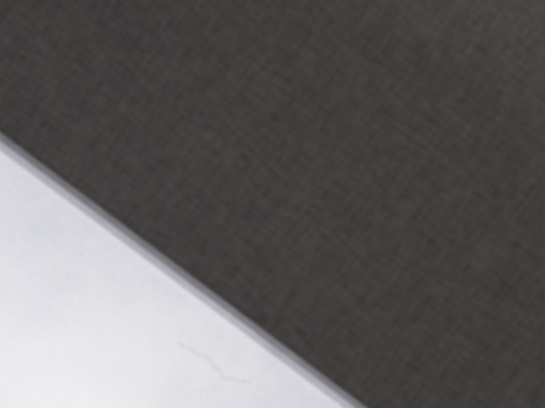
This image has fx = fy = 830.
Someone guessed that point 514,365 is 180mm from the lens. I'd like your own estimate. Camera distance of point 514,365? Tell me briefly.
Depth: 1085mm.
